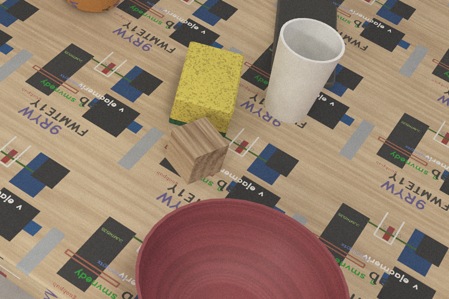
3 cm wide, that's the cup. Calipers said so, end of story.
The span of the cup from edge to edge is 3 cm.
